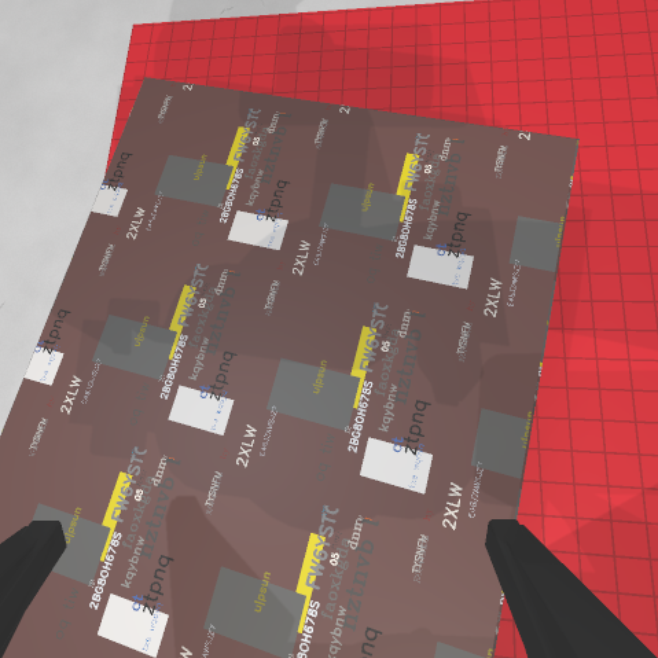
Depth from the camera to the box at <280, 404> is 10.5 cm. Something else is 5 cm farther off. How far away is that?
15.5 cm.
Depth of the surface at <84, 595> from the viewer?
10.2 cm.
